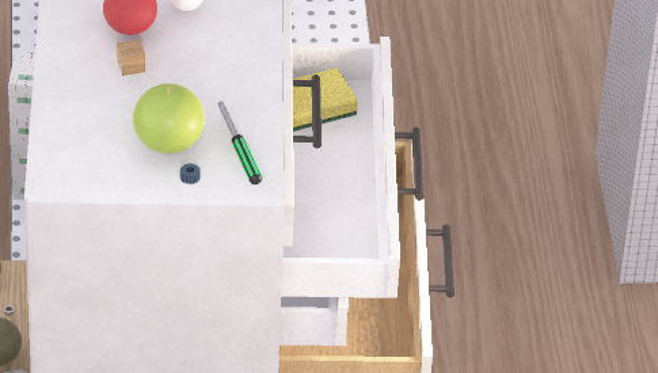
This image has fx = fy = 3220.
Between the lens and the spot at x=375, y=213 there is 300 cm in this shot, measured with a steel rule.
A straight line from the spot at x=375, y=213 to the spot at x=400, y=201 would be 20 cm long.
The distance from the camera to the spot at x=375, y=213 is 300 cm.
